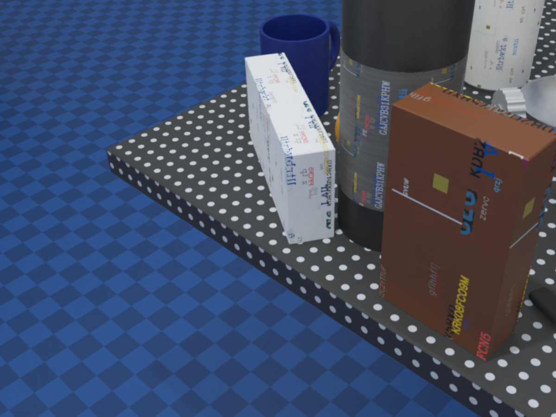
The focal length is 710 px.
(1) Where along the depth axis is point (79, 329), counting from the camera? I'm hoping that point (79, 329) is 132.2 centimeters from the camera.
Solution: 139.3 centimeters.
